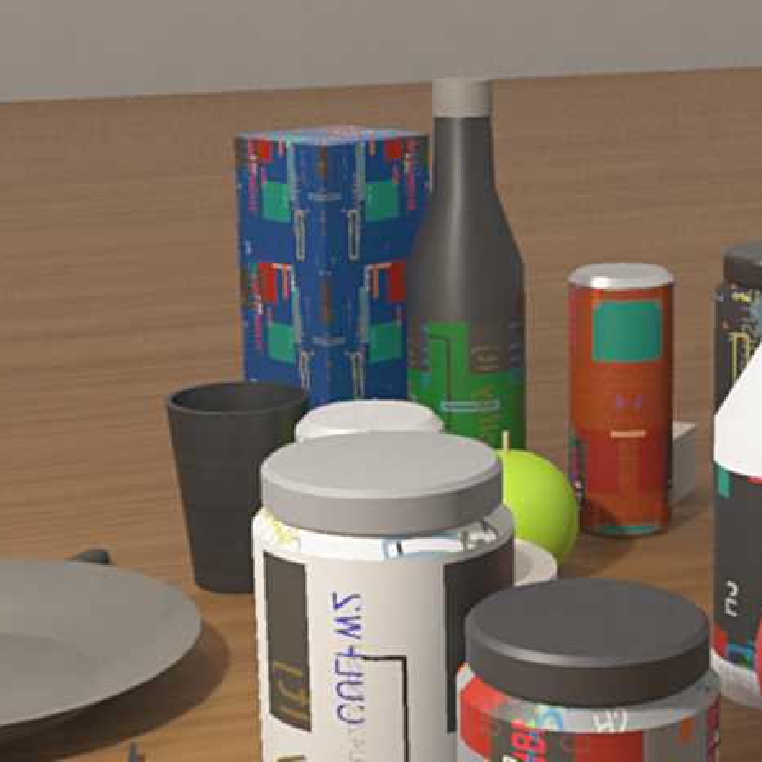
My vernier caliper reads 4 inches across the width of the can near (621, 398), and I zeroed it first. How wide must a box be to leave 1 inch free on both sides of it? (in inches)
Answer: That would be 6 inches.
